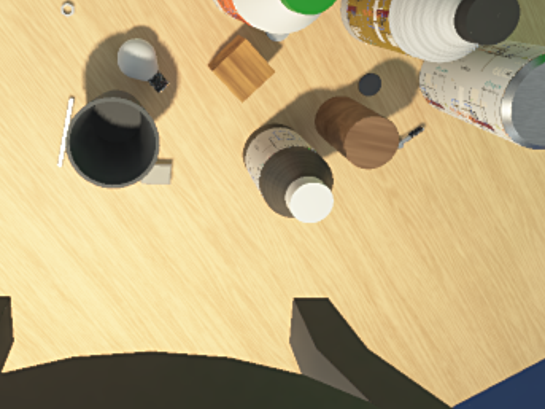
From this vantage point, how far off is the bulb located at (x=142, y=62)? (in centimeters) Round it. 42cm.
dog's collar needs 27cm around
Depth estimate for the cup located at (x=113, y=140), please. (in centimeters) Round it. 47cm.
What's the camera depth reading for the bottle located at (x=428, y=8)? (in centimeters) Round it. 36cm.
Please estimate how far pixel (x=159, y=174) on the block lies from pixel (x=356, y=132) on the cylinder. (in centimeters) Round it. 17cm.
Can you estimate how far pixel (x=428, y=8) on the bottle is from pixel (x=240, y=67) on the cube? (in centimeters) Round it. 14cm.
